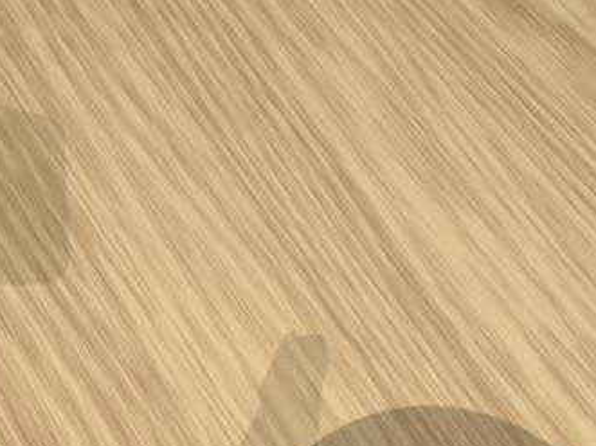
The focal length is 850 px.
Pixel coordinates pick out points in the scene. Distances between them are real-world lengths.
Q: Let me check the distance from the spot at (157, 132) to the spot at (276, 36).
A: 4.8 cm
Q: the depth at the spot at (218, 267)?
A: 24 cm
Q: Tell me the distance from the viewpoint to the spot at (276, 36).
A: 26.6 cm
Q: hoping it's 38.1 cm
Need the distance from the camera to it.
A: 26.6 cm
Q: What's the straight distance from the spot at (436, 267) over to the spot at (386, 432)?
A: 4.8 cm
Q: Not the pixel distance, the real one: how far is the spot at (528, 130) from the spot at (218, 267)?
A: 10 cm
